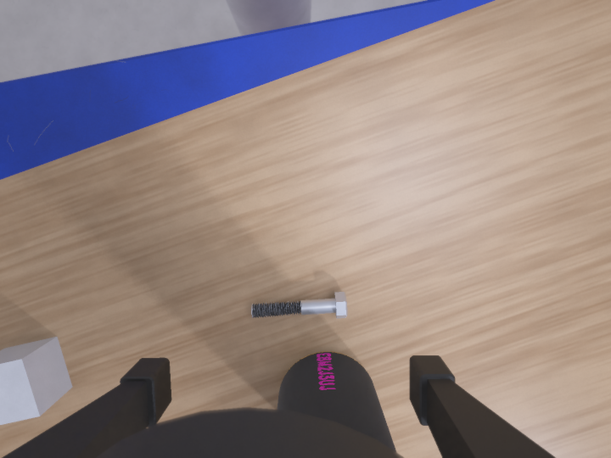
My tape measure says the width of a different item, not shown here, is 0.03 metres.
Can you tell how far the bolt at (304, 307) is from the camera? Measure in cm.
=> 22.5
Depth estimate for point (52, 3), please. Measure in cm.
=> 92.2
